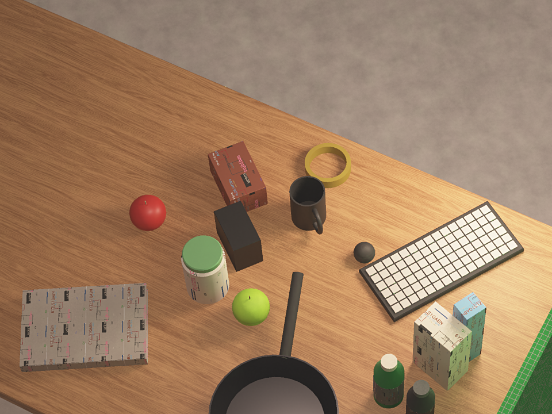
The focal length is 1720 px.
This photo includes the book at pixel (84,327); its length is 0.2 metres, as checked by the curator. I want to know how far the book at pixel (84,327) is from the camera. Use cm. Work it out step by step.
Physical span ≈ 20.0 cm (as stated)
Edges: (21, 331), (147, 323)
Apparent span = sqrt((147 - 21)^2 + (331 - 323)^2) = 126 px
Depth = focal length * physical span / apparent span = 1720 * 20.0 / 126 = 273.0 cm
